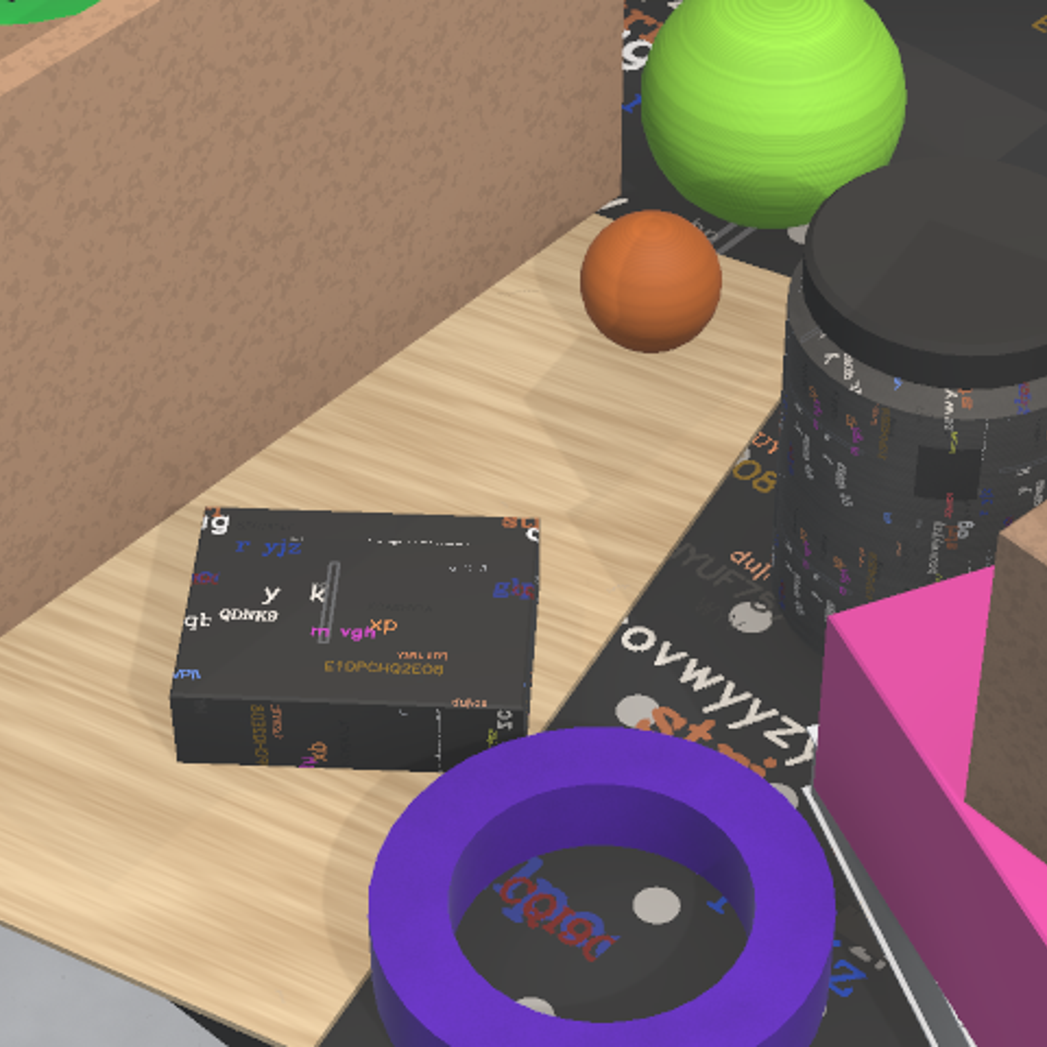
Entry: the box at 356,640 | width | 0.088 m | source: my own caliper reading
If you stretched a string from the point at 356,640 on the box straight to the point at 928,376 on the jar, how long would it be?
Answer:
0.159 m
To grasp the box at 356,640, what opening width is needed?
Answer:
The answer is 0.088 m.
